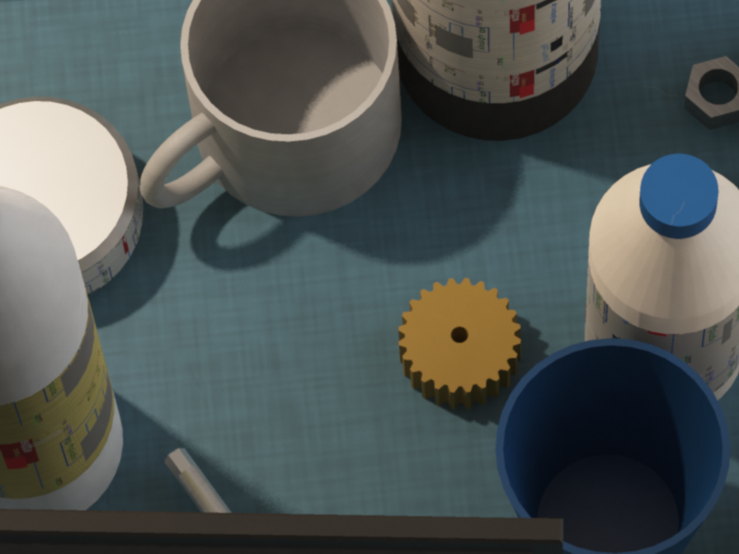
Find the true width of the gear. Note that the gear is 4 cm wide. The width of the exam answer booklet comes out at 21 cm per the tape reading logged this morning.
4 cm
